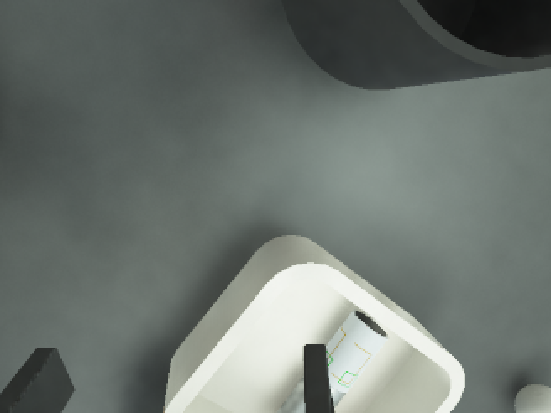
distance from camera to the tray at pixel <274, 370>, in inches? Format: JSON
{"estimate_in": 7.7}
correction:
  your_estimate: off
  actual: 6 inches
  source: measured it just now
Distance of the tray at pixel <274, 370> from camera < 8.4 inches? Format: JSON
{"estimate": true}
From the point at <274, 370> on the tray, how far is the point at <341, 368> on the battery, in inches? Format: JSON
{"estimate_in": 1.1}
